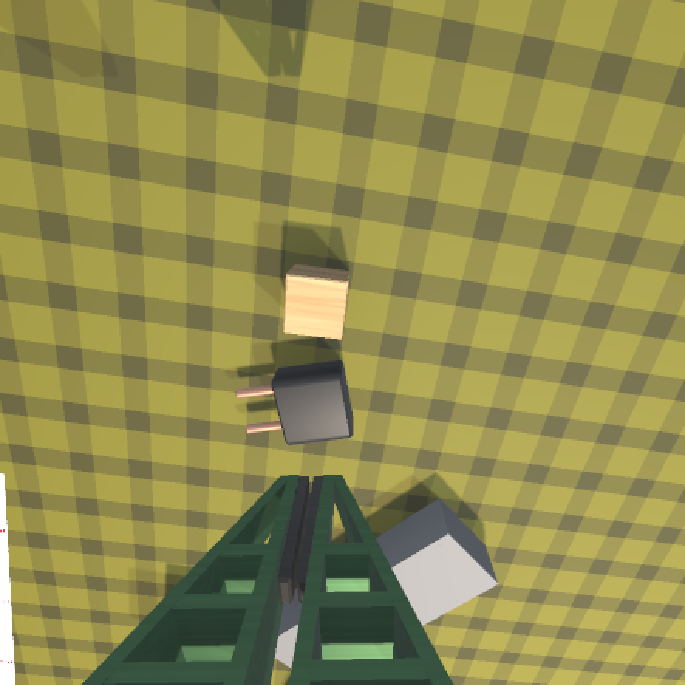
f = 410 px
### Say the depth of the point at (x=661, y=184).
161 mm

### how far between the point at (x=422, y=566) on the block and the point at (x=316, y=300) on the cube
147 mm

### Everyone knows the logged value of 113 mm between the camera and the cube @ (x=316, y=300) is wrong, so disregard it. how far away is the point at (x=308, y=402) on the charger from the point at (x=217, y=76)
130 mm

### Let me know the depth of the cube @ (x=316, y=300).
161 mm

